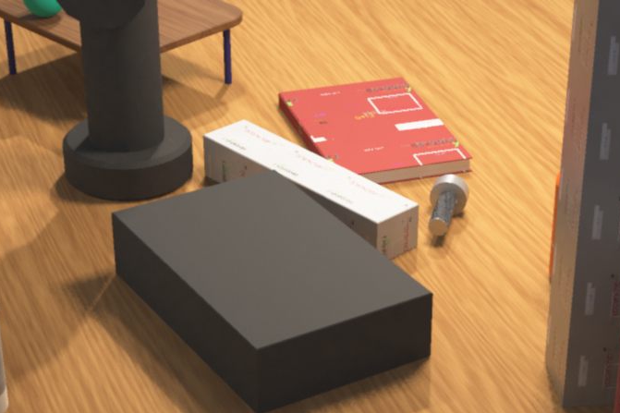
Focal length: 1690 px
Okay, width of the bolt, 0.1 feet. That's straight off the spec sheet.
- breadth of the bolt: 0.1 feet
